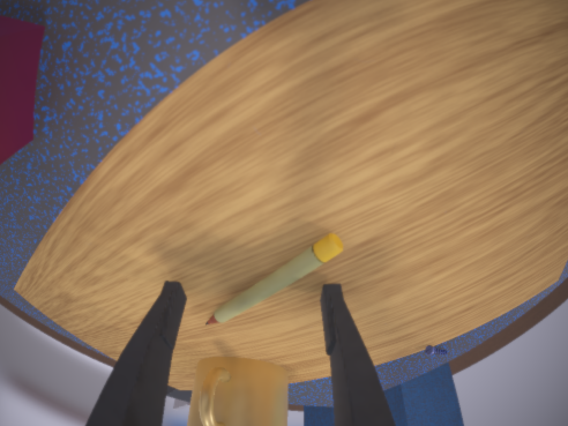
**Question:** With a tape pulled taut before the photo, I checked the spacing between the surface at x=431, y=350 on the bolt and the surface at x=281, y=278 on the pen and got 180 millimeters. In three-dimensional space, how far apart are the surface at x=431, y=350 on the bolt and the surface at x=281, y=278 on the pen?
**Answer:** 180 millimeters

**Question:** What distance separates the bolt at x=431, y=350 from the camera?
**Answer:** 190 millimeters

